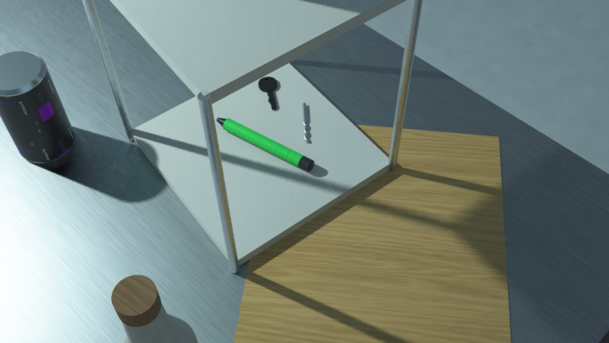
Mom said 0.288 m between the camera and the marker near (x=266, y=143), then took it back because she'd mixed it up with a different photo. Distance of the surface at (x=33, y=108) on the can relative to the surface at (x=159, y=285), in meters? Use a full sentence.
Going straight from the surface at (x=33, y=108) on the can to the surface at (x=159, y=285) covers 0.233 m.

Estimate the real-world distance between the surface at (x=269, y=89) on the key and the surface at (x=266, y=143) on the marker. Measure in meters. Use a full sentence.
The vector from the surface at (x=269, y=89) on the key to the surface at (x=266, y=143) on the marker has a length of 0.095 m.

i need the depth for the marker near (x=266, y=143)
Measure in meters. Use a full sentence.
Relative to the camera, the marker near (x=266, y=143) sits at a depth of 0.804 m.

